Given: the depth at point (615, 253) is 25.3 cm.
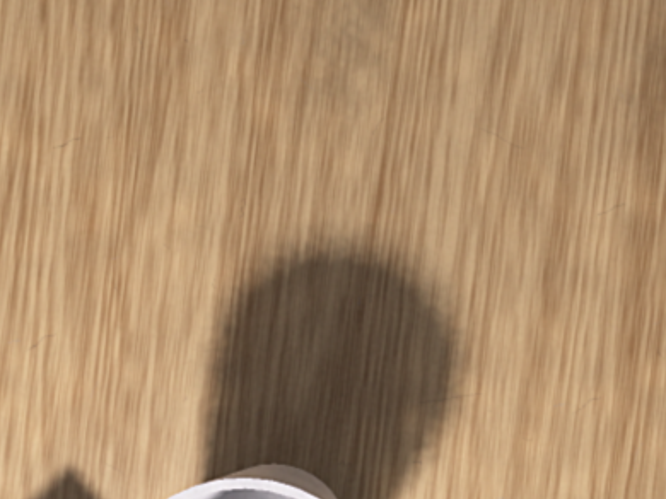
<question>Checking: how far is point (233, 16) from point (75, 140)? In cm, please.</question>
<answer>7 cm</answer>
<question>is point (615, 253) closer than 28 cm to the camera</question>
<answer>yes</answer>
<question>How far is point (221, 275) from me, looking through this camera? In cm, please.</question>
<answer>25.8 cm</answer>
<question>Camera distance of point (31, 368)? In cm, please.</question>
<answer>25.8 cm</answer>
